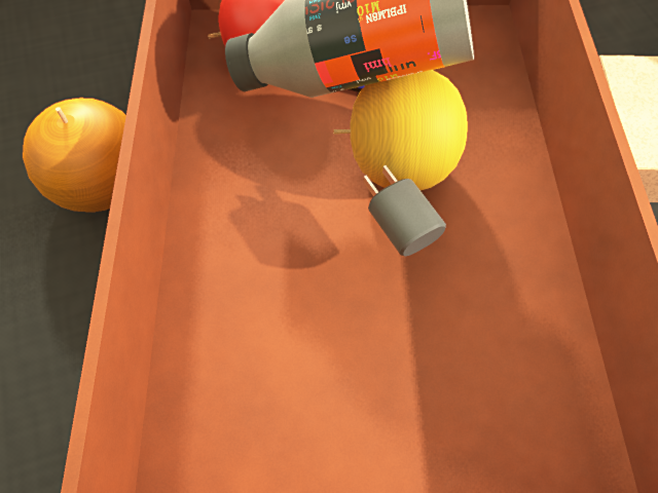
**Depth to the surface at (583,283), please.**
332 mm.

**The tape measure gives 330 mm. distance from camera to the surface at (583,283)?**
330 mm.

